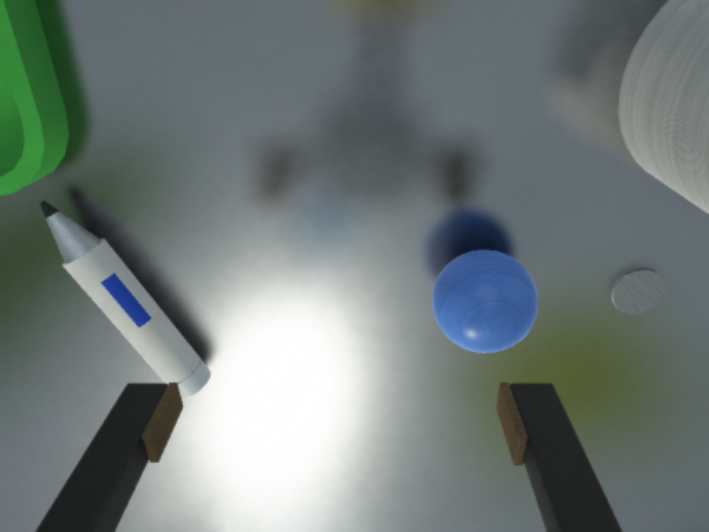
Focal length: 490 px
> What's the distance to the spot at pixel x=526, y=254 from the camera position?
8 in
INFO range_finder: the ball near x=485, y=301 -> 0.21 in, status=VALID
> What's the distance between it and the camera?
That 0.21 in doesn't fit this picture. I'd estimate 6.8 in.
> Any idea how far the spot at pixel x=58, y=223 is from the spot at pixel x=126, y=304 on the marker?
1.6 in
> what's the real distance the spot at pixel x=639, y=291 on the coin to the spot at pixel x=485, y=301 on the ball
3.2 in
